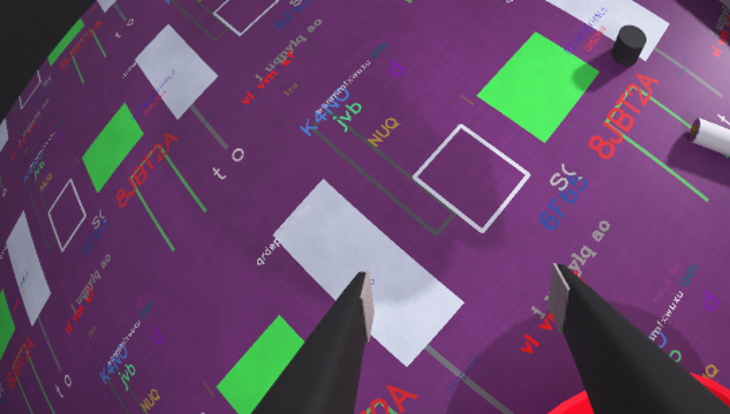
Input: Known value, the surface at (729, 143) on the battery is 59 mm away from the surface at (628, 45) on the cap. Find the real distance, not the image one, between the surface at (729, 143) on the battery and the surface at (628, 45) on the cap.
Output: 59 mm.
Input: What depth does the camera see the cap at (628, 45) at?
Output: About 136 mm.
